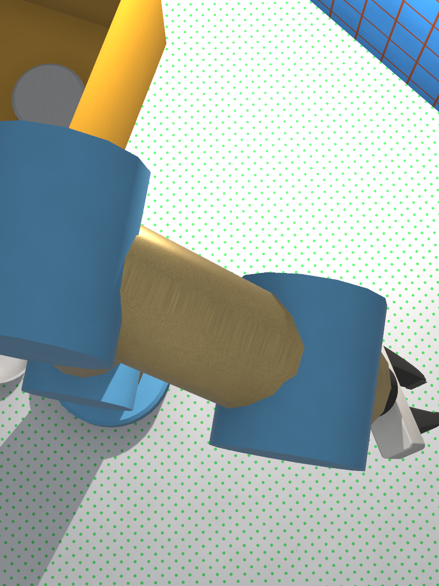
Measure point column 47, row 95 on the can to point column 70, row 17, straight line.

4.8 inches

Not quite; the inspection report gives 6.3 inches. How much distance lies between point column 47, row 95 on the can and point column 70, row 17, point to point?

6.3 inches

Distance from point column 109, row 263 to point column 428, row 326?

32 inches

